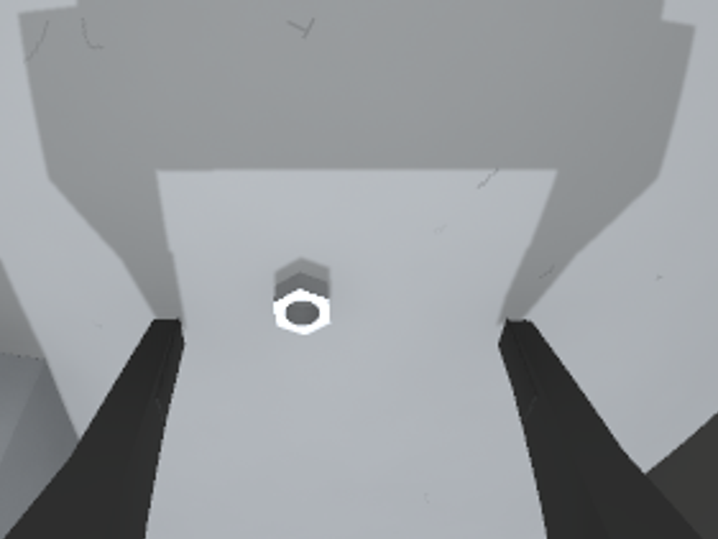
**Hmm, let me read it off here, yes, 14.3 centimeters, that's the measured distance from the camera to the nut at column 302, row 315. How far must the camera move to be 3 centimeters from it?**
11.3 centimeters

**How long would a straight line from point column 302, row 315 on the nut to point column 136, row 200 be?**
5.2 centimeters

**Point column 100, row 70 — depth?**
10.1 centimeters

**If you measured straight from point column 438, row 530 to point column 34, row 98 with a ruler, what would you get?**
24.5 centimeters

